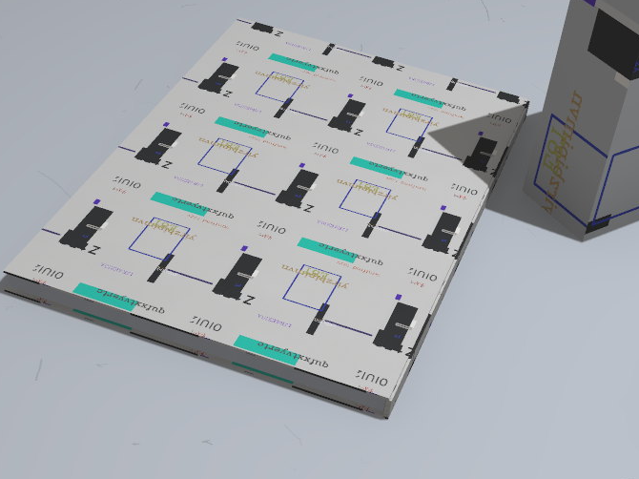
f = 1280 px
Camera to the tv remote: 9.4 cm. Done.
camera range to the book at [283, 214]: 51.9 cm
